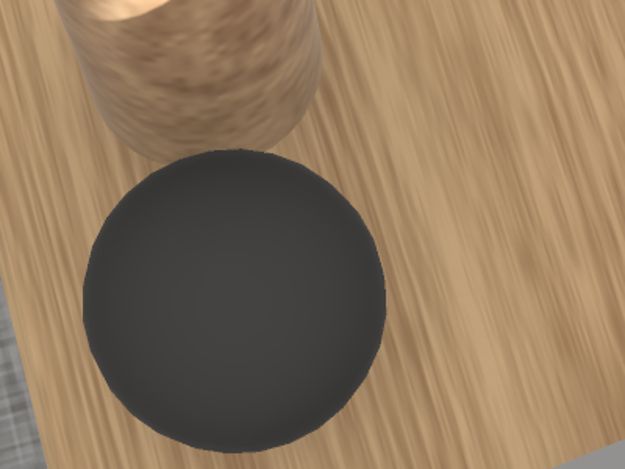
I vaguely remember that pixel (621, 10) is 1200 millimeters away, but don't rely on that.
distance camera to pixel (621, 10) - 442 millimeters
